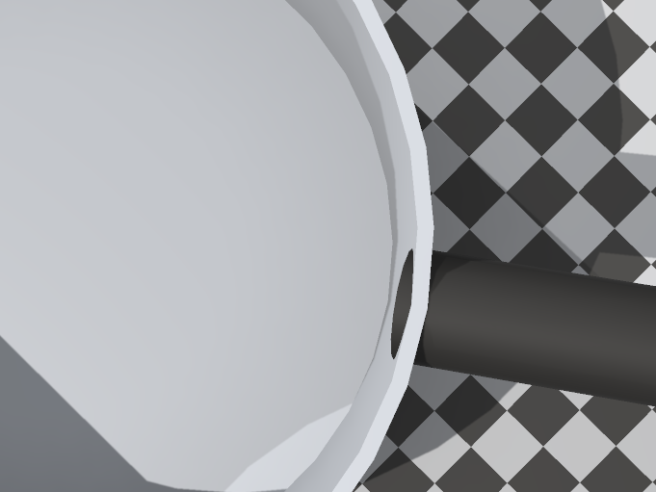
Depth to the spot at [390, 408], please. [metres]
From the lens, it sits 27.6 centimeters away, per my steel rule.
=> 0.276 meters
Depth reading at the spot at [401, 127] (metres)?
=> Around 0.282 meters
